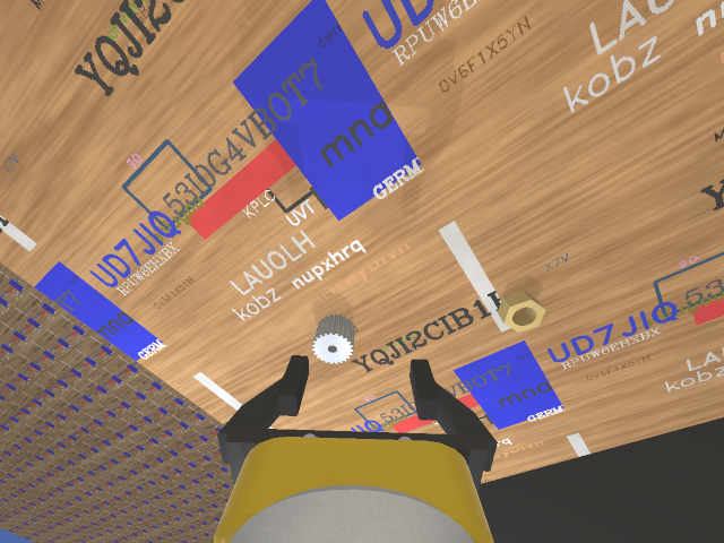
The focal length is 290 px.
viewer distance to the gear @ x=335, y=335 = 22 centimeters
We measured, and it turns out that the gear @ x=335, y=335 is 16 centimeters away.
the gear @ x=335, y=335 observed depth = 16 centimeters
